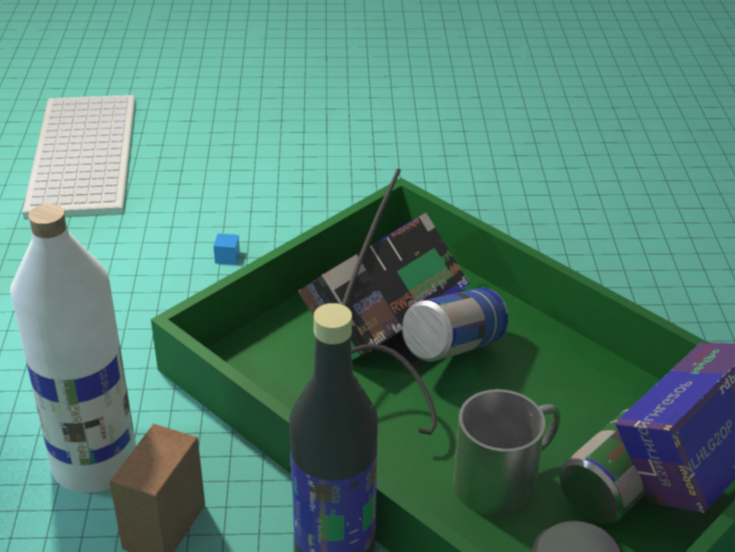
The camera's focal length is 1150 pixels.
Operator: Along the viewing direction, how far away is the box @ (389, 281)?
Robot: ~50.9 in
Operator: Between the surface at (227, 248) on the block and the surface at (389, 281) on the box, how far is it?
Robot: ~9.9 in
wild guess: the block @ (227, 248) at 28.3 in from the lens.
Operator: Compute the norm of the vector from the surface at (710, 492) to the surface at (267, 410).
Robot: ~17 in
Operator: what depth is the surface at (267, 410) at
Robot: ~45.5 in
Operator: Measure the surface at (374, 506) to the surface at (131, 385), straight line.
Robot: ~14.7 in
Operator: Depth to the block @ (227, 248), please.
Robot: ~56.7 in
